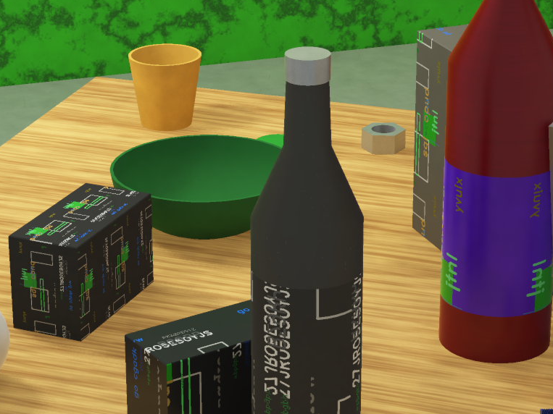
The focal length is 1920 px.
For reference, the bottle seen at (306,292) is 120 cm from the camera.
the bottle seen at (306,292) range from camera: 120 cm
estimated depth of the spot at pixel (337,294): 121 cm
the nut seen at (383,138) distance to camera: 182 cm
